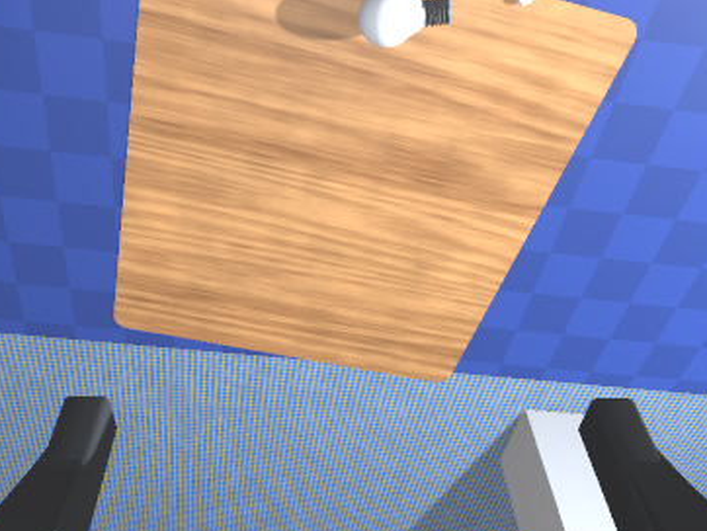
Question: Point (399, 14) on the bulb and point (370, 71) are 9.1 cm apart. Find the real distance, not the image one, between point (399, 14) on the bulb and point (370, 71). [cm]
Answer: 9.1 cm.

